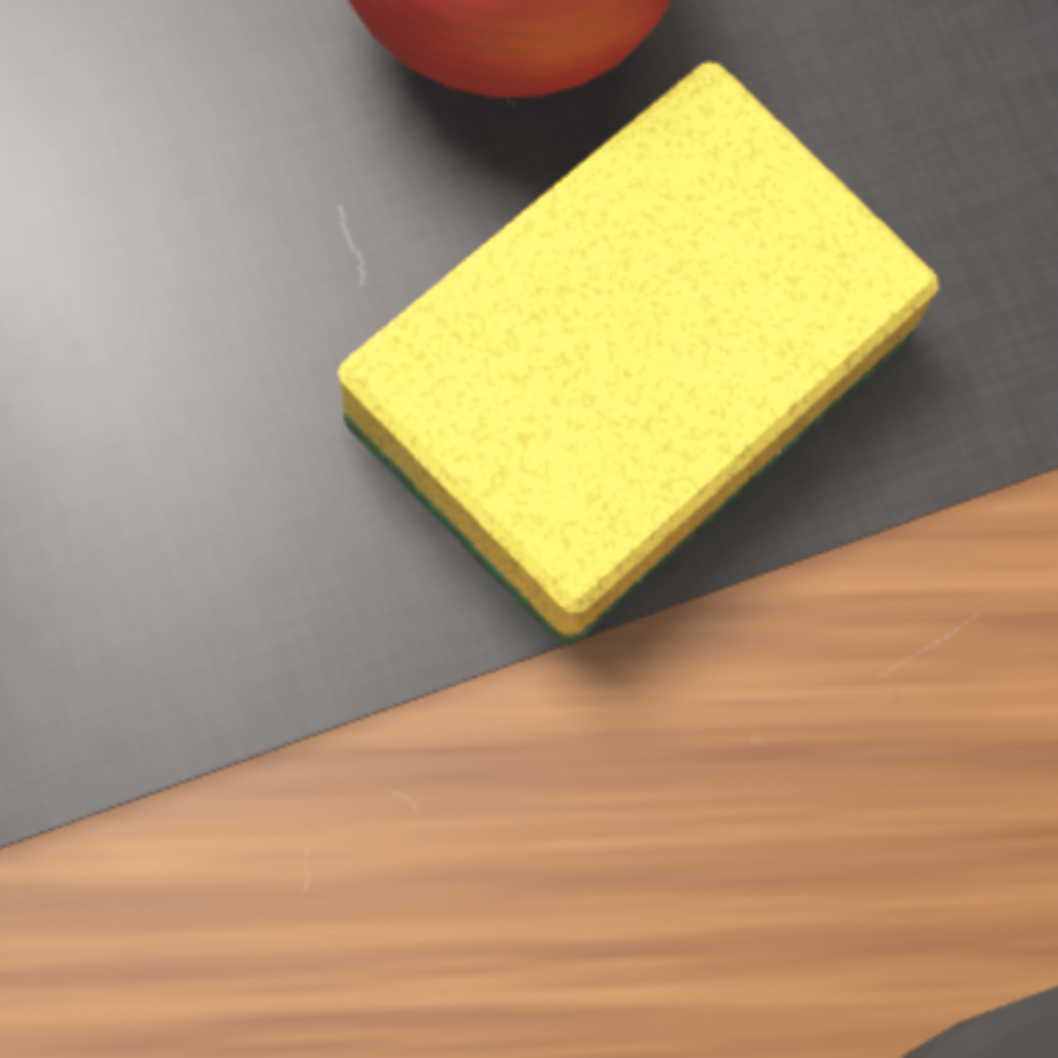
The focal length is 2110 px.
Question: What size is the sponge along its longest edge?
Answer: Probably 95 mm.

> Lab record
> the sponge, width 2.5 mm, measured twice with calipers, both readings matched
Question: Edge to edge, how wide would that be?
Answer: That 2.5 mm doesn't fit this picture. I'd estimate 63 mm.

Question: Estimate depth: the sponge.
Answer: The camera is 374 mm from the sponge.

